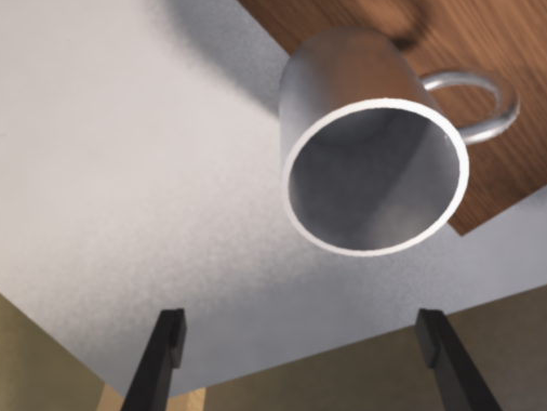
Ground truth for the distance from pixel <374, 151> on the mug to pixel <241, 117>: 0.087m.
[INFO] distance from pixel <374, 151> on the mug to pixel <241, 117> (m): 0.087
